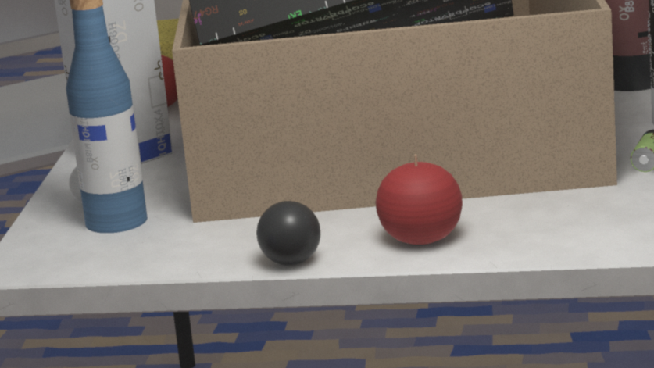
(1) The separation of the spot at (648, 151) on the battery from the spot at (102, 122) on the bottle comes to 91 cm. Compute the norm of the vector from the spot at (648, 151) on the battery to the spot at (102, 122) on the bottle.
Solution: 91 cm
